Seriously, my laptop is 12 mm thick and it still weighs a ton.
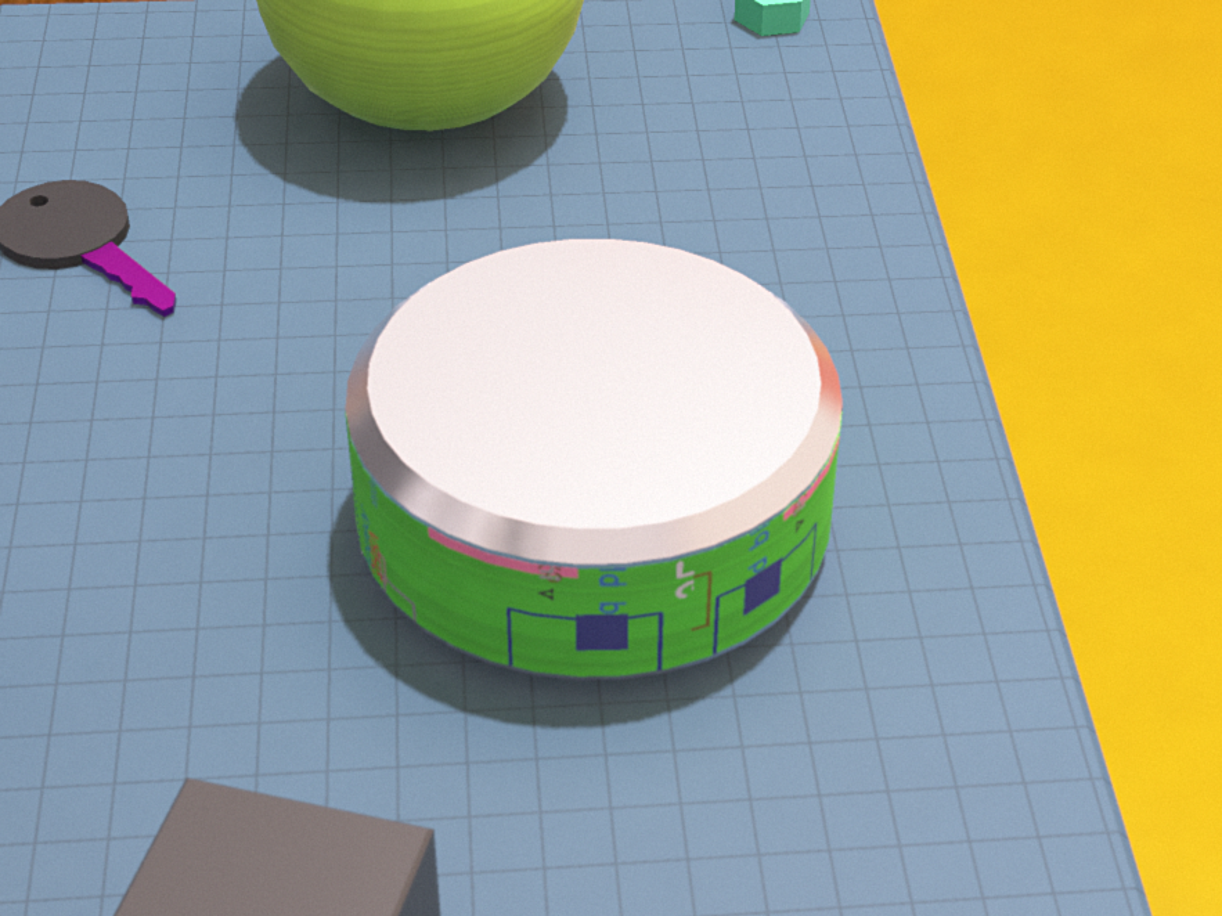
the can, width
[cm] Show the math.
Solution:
Depth ≈ 38.3 cm
Endpoints: (348, 435), (834, 482)
Size in the image = sqrt((834 - 348)^2 + (482 - 435)^2) = 488 px
Focal length ≈ 2280 px
Actual size = depth * size in the image / focal length = 38.3 * 488 / 2280 = 8.2 cm
